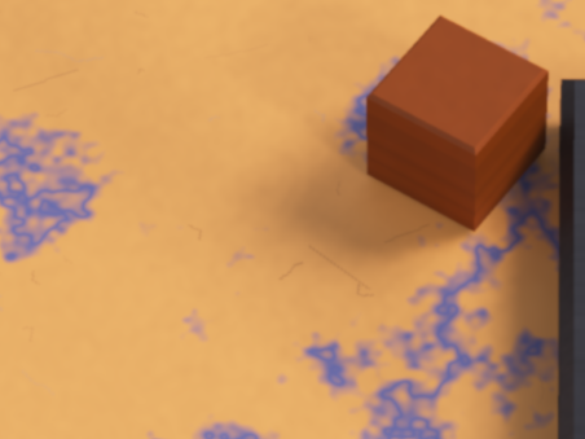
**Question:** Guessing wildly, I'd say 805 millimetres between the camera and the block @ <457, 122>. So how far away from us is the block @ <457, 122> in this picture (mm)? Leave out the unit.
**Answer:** 585

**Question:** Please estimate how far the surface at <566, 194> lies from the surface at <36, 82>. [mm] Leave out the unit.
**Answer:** 88

